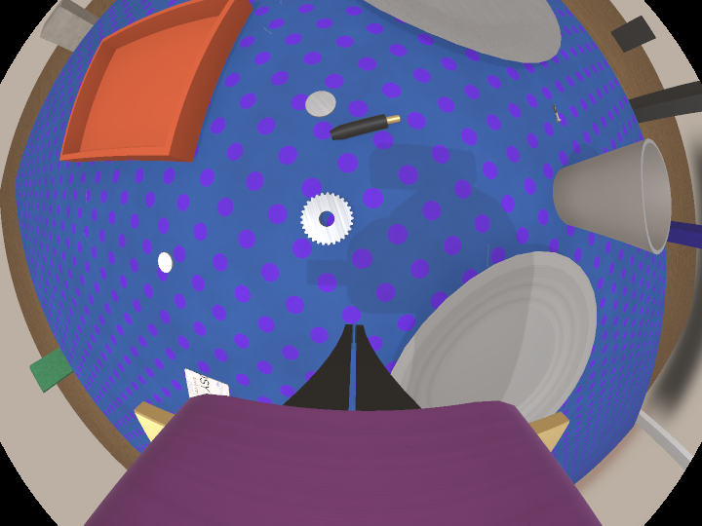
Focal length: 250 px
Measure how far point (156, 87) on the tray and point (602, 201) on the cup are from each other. 39.6 centimeters.
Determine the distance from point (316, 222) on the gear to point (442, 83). 15.3 centimeters.
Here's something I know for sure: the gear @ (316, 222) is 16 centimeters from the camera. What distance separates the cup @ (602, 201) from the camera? 10.2 centimeters.
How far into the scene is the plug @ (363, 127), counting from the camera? 14.6 centimeters.
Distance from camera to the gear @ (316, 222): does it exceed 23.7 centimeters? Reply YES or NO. NO.
